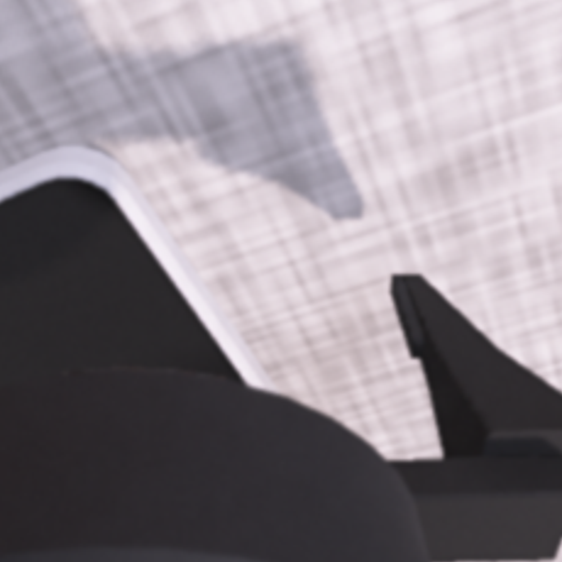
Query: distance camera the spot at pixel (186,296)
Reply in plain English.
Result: Its depth is about 14.4 cm.
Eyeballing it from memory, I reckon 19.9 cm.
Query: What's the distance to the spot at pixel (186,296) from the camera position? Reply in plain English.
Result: That's 14.4 cm.
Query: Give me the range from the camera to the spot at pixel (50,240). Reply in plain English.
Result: Maybe 13.2 cm.
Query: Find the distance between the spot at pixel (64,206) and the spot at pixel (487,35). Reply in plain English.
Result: My estimate is 7.7 cm.
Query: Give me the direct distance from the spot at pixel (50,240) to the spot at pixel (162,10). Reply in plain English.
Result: About 4.6 cm, straight-line.
